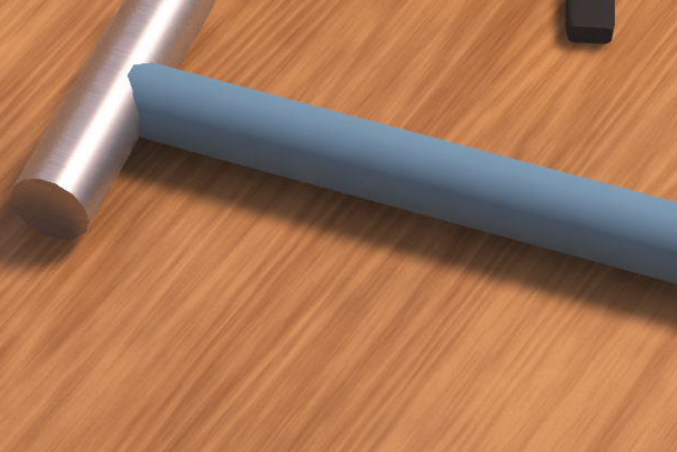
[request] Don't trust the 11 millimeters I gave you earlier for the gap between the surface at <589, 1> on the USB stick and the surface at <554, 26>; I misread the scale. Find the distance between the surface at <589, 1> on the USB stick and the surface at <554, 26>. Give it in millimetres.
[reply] About 15 millimeters, straight-line.
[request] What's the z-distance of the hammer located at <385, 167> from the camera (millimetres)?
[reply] 946 millimeters or so.
